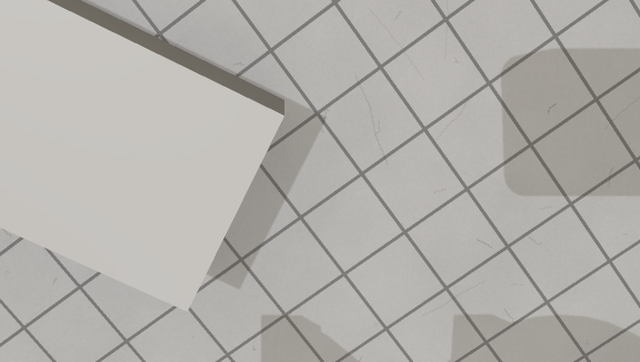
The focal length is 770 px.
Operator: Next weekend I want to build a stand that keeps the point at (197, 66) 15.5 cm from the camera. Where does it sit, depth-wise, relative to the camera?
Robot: Close to 19.3 cm.
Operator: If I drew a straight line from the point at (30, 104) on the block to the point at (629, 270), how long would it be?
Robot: Around 17.4 cm, point to point.
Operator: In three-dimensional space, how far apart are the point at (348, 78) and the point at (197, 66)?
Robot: roughly 4.4 cm
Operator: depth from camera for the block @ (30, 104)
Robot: Roughly 18.1 cm from the viewpoint.
